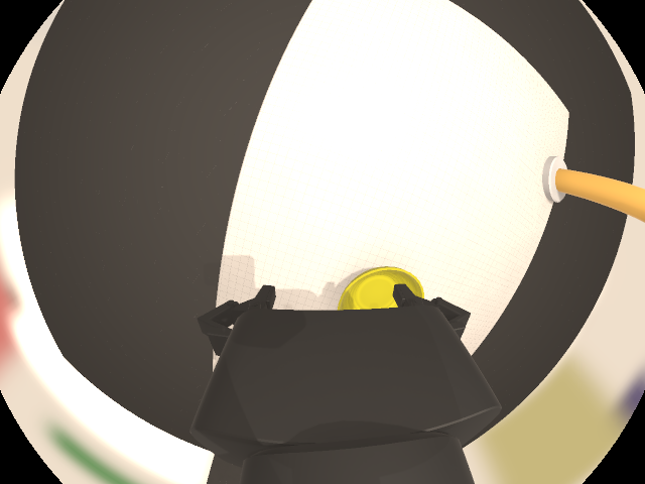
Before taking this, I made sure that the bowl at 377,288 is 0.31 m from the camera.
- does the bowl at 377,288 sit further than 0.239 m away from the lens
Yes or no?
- Yes.
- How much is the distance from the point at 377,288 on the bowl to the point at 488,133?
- 0.295 m.
